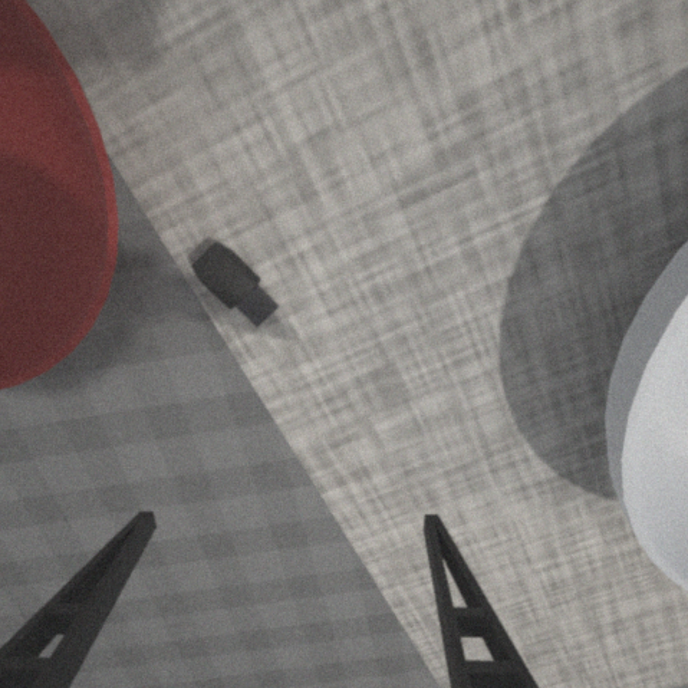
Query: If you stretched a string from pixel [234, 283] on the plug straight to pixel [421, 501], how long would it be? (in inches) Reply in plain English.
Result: A straight line from pixel [234, 283] on the plug to pixel [421, 501] would be 5.5 in long.
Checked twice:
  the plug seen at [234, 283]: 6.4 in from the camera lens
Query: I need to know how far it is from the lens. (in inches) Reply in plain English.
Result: The distance between the lens and the plug seen at [234, 283] is 6.4 in.
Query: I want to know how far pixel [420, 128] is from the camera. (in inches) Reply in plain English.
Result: The camera depth at pixel [420, 128] is 5.9 in.
